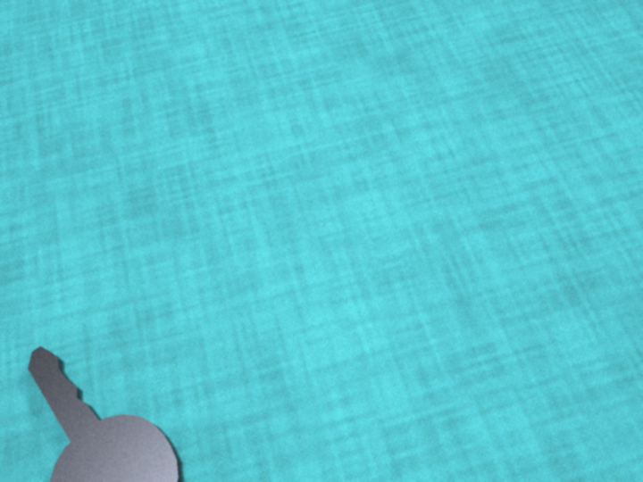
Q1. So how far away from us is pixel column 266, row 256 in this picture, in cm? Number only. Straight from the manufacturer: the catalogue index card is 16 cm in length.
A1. 15.5

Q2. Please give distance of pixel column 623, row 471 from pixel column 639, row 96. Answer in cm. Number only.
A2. 10.1

